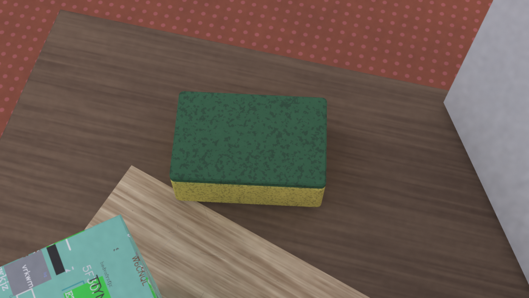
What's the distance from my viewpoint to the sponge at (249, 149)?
44 centimetres

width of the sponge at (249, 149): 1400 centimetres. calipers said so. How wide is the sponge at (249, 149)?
1400 centimetres can't be right. It looks like about 10 centimetres.

